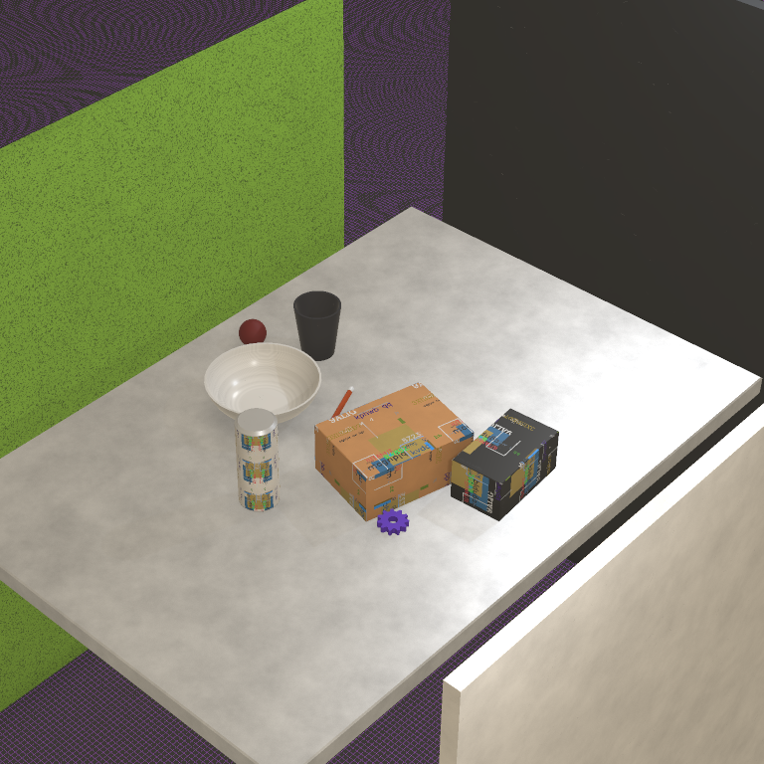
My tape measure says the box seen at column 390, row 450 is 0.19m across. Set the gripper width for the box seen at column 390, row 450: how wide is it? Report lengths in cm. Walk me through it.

Actual span = 19.0 cm (as stated)
So the width is 19.0 cm.
